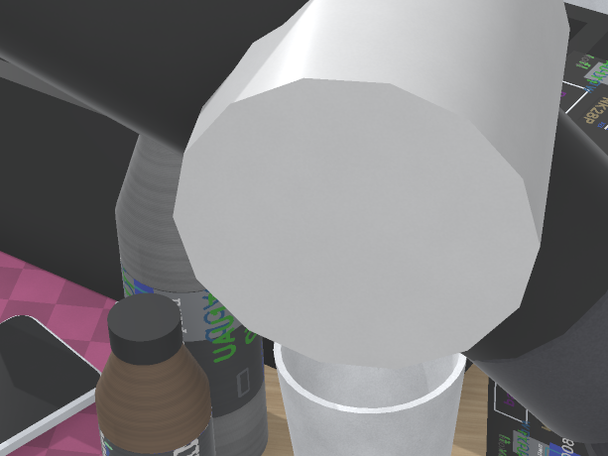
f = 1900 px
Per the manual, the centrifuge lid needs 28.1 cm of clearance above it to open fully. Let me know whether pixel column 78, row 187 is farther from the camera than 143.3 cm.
no
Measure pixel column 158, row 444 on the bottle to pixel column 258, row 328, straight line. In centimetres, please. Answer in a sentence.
The straight-line distance between pixel column 158, row 444 on the bottle and pixel column 258, row 328 is 28.1 cm.
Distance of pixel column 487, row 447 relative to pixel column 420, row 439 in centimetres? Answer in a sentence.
The vector from pixel column 420, row 439 to pixel column 487, row 447 has a length of 7.7 cm.
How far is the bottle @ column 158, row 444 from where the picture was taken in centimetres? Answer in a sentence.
In camera coordinates, the bottle @ column 158, row 444 has a depth of 78.3 cm.
